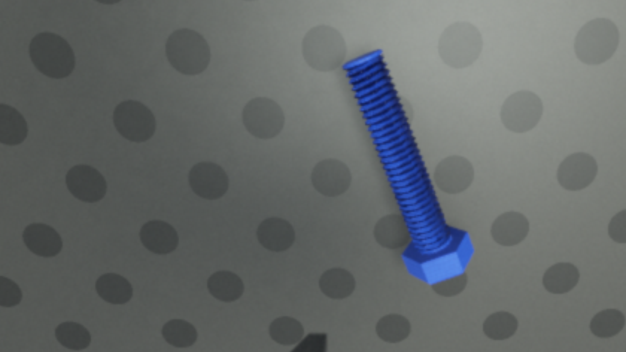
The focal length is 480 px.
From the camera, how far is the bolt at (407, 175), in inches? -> 8.6 in
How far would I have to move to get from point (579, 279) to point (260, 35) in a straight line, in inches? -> 8.5 in
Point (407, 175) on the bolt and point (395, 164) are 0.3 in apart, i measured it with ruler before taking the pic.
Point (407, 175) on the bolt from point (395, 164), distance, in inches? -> 0.3 in
